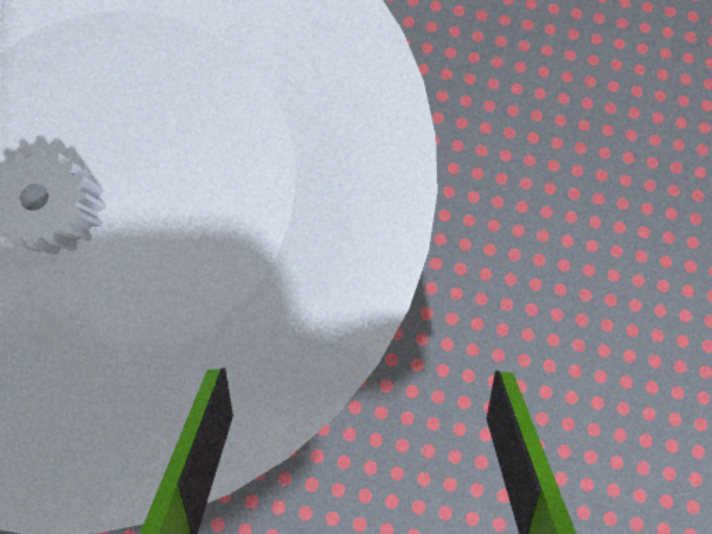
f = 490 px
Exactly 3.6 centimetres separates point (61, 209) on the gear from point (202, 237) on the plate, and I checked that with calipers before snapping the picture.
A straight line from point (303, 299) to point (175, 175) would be 5.3 centimetres long.
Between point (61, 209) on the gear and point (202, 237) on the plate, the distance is 3.6 centimetres.
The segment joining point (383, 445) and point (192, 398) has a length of 5.3 centimetres.
